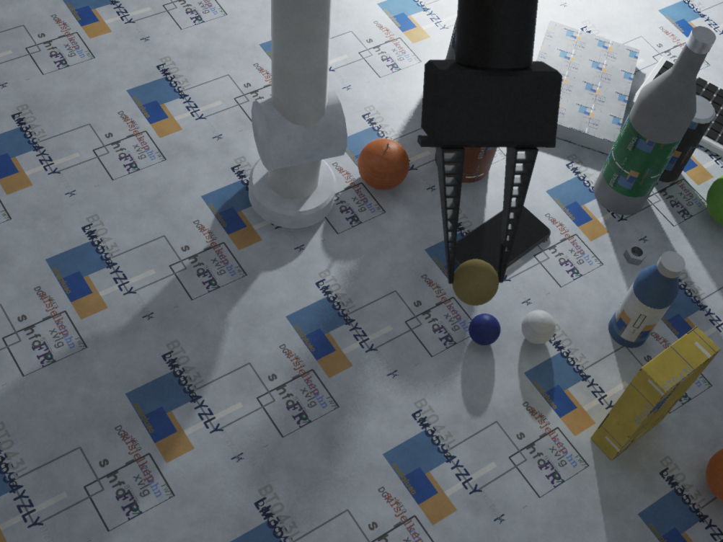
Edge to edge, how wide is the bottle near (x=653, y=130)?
7.3 cm.
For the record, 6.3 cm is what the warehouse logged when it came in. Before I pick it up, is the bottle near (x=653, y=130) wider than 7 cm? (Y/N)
N.
